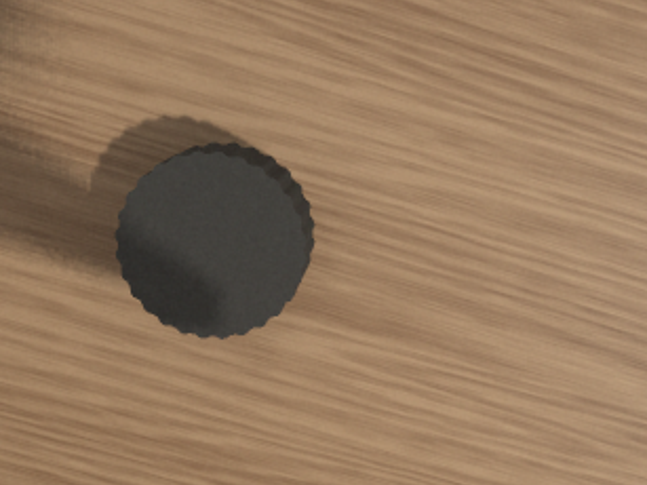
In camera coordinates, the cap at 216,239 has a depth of 0.18 m.
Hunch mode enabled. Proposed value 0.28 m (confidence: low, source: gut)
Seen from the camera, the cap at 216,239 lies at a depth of 0.18 m.
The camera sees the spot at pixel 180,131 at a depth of 0.19 m.
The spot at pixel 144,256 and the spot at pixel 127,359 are 0.03 m apart.
